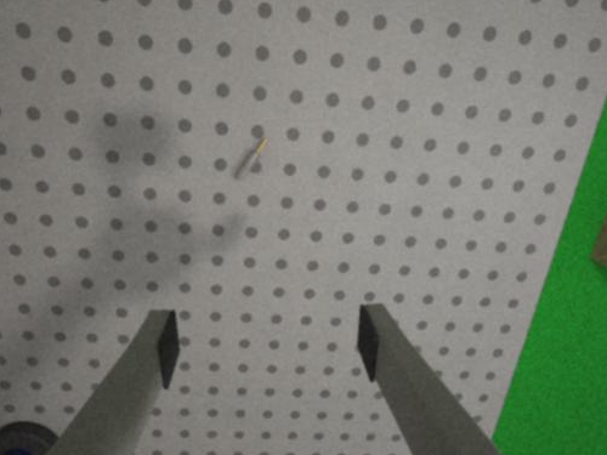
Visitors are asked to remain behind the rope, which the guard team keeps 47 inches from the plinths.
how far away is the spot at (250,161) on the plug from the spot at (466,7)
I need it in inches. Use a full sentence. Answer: A string stretched from the spot at (250,161) on the plug to the spot at (466,7) would measure 10.2 inches.
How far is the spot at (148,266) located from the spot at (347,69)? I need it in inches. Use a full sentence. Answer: The Euclidean distance from the spot at (148,266) to the spot at (347,69) measures 12 inches.
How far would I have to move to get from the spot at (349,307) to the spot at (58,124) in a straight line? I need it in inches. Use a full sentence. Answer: From the spot at (349,307) to the spot at (58,124) it is 15 inches.
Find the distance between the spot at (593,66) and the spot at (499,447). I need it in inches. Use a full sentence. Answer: Measured point to point, the spot at (593,66) and the spot at (499,447) are 74.4 inches apart.
